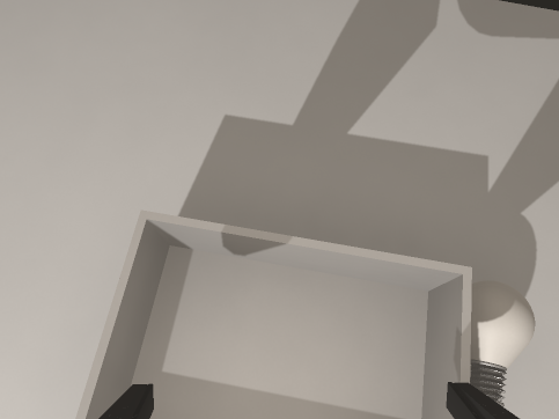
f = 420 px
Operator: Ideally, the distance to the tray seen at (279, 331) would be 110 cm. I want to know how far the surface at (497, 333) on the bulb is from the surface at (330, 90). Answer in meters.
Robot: 0.121
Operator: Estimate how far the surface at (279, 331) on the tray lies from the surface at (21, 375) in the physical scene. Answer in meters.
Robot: 0.094
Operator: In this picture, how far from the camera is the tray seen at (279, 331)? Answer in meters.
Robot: 0.156
